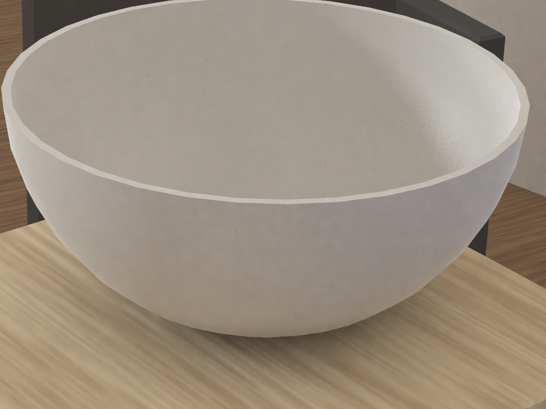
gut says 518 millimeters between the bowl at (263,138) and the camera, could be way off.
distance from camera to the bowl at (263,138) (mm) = 720
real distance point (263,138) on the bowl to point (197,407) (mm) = 150
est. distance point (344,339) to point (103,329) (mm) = 79
